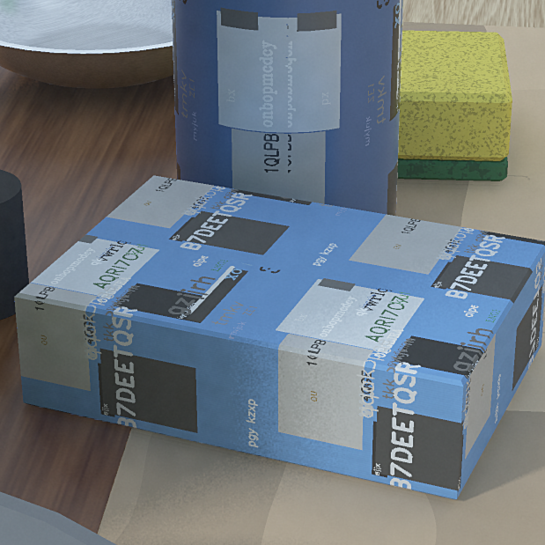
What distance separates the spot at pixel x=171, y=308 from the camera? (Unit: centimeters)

37.3 centimetres

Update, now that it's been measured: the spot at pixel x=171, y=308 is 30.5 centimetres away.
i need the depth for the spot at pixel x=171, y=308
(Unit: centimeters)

30.5 centimetres

